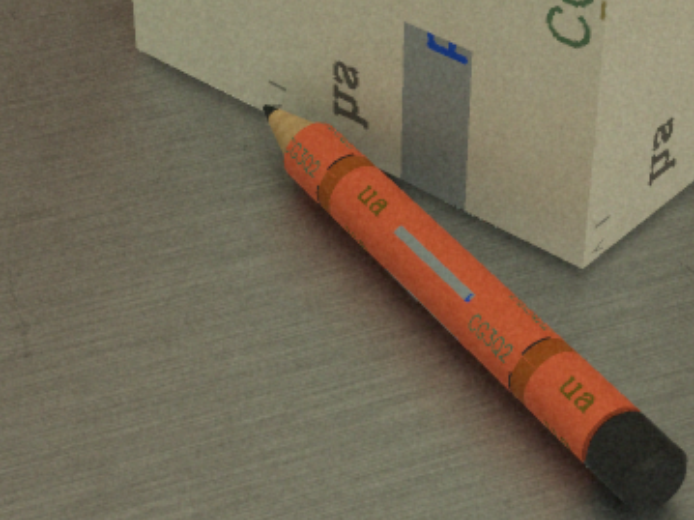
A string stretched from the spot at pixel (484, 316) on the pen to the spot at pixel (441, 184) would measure 4 cm.
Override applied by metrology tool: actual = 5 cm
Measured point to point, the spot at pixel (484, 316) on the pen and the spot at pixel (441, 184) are 5 cm apart.
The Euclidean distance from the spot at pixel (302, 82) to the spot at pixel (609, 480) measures 12 cm.
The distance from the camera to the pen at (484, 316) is 37 cm.
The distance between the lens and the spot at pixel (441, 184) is 41 cm.
